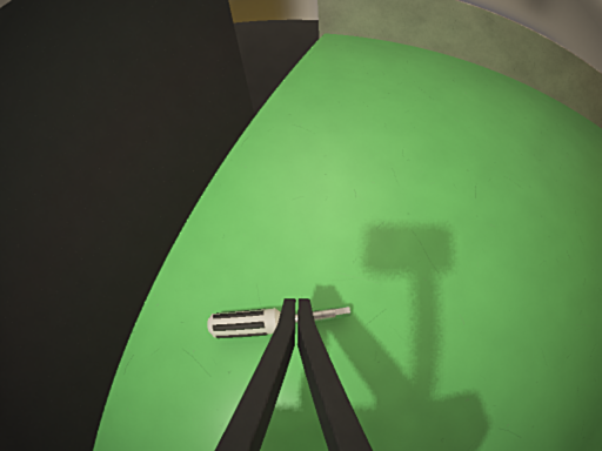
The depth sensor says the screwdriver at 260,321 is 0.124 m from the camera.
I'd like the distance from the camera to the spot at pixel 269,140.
0.211 m
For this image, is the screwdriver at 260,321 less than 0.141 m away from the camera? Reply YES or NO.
YES
